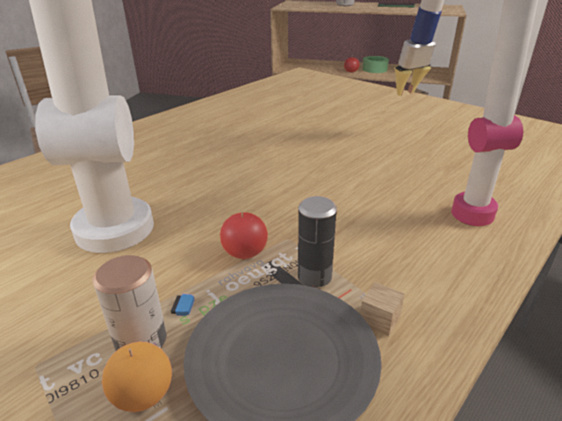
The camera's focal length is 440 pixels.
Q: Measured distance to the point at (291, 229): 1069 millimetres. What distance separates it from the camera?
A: The stated value is 1069 millimetres.
